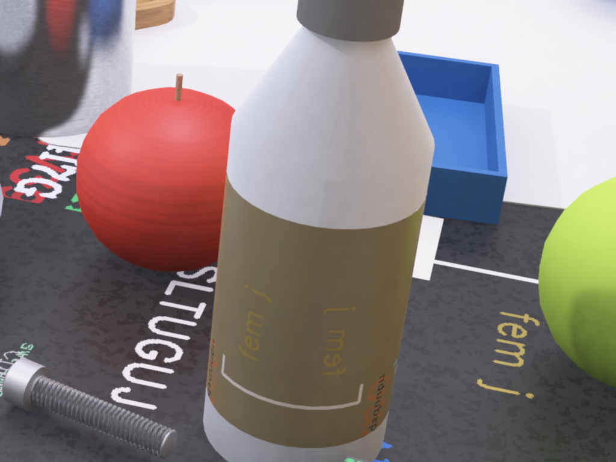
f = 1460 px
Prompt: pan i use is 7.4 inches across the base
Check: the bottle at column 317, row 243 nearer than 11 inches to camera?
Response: no

